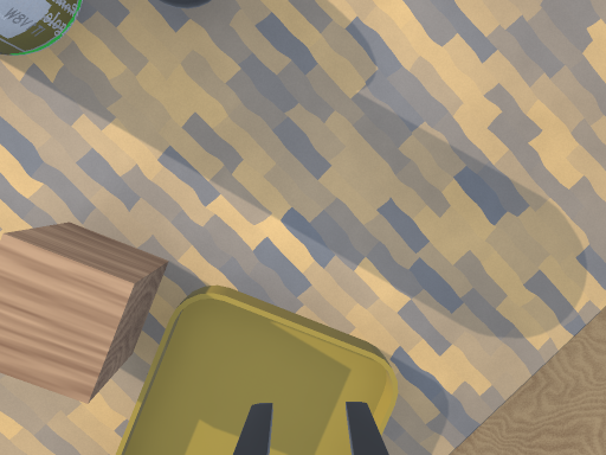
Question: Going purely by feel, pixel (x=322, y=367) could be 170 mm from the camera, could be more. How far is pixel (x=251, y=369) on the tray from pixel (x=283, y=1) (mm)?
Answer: 177 mm

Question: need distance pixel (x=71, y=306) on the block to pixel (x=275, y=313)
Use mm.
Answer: 85 mm

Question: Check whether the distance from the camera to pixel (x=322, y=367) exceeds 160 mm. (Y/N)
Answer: Y

